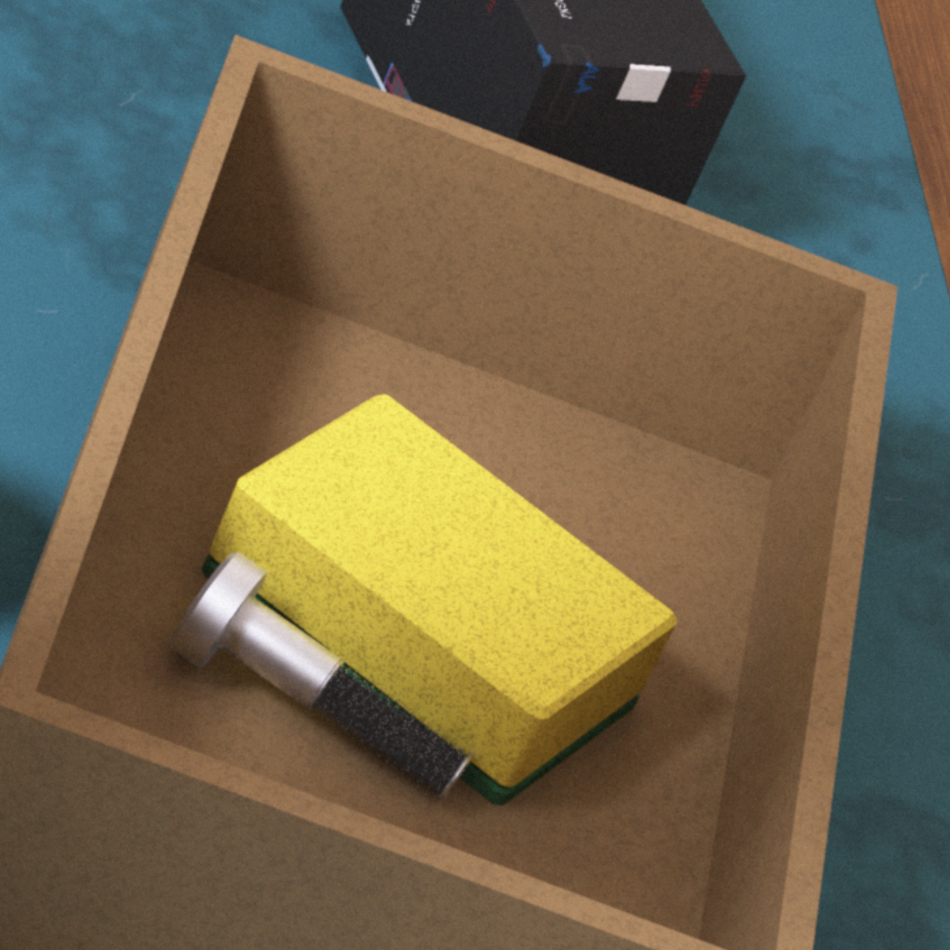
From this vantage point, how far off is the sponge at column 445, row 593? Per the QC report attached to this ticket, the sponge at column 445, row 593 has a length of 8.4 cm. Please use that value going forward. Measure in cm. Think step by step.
True size = 8.4 cm (given)
Edges: (268, 461), (607, 727)
Apparent size = √((607 - 268)² + (727 - 461)²) = 431 px
Focal length ≈ 4580 px
Depth = focal length × true size / apparent size = 4580 × 8.4 / 431 = 89.3 cm
